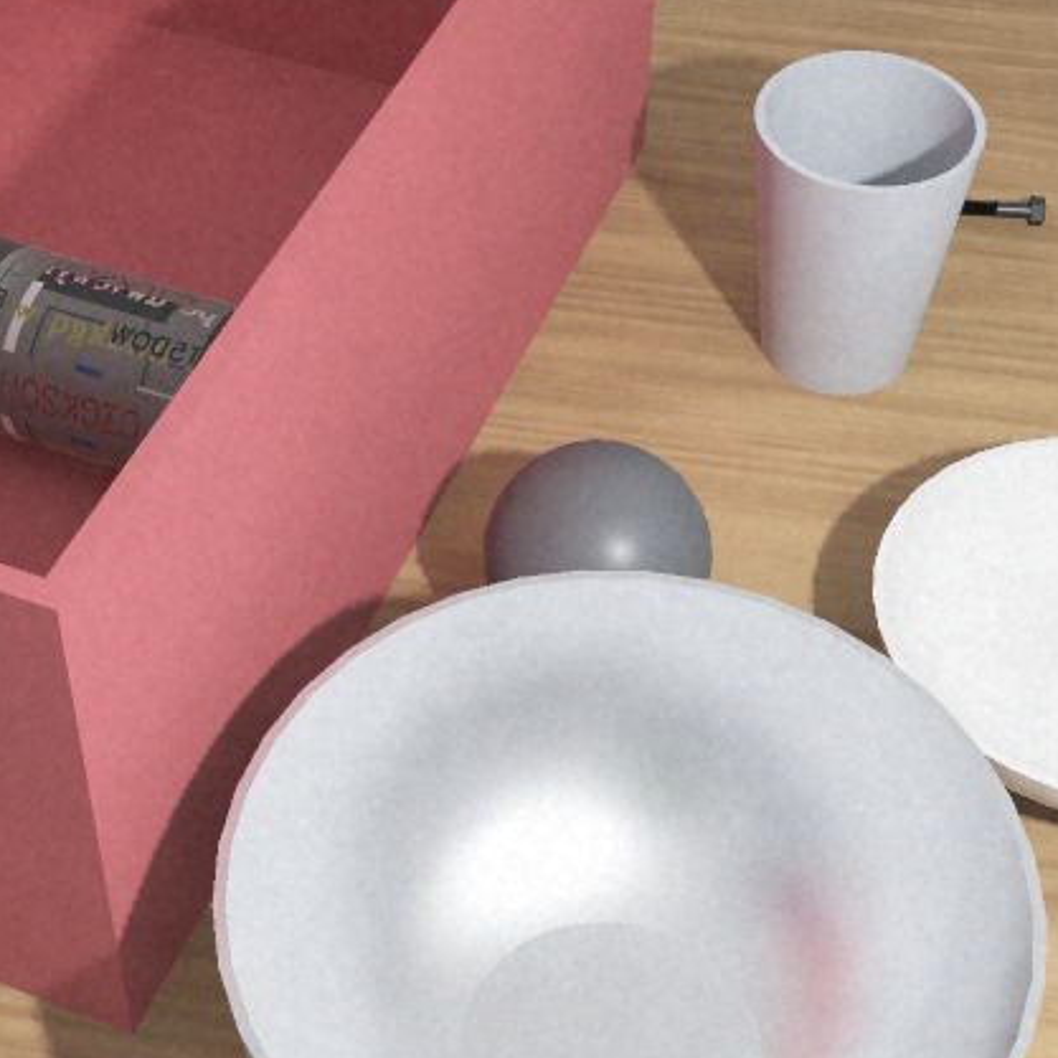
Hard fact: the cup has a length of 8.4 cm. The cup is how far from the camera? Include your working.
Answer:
Physical size = 8.4 cm (from the question)
Edge pixels: (785, 375), (892, 55)
Size in pixels = √((892 - 785)² + (375 - 55)²) = 337 px
Focal length ≈ 2380 px
Depth = focal length · physical size / size in pixels = 2380 · 8.4 / 337 = 59.3 cm
